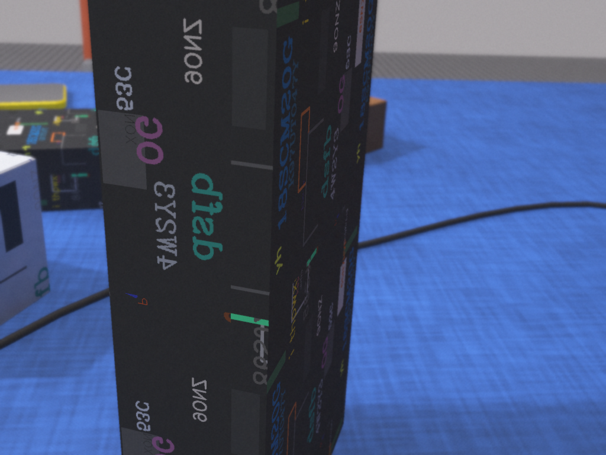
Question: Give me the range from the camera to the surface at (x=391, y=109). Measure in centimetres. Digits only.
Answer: 68.9

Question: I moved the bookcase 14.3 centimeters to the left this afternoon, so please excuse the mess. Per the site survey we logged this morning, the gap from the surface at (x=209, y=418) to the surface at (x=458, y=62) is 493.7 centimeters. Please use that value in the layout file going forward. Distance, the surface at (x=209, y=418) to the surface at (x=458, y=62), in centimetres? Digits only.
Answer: 493.7

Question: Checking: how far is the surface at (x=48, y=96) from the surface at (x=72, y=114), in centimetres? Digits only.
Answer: 19.3

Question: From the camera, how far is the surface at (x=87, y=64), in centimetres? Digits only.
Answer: 169

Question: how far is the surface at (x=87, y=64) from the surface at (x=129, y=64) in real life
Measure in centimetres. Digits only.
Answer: 165.9

